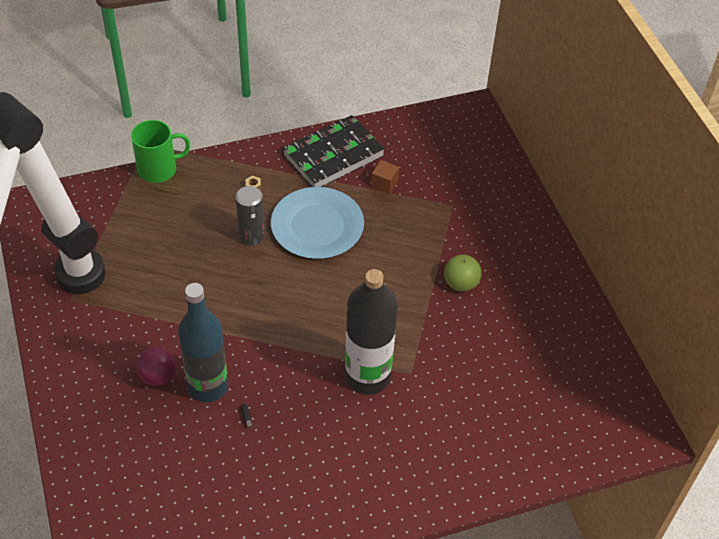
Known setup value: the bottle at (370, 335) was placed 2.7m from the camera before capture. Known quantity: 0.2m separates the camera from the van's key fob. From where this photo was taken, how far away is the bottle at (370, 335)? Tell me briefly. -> Measured from the camera, the bottle at (370, 335) is 2.7m away.
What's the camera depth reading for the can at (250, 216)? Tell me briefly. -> The range from the camera to the can at (250, 216) is 3.09m.
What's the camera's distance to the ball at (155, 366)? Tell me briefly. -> The z-distance from the camera to the ball at (155, 366) is 2.84m.
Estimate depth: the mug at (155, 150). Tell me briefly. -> Seen from the camera, the mug at (155, 150) lies at a depth of 3.23m.
